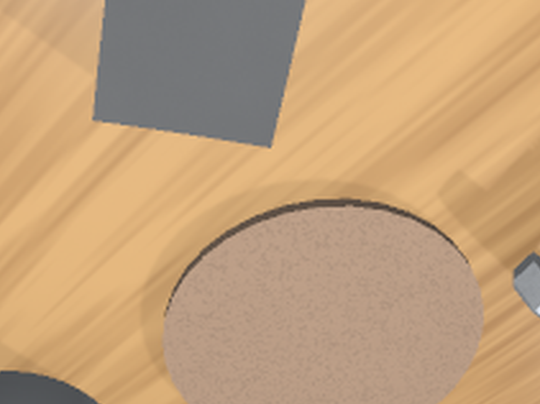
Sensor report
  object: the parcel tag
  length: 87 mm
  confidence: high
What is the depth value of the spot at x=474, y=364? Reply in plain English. Looks like 207 mm.
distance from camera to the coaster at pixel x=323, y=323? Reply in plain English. Estimated at 188 mm.
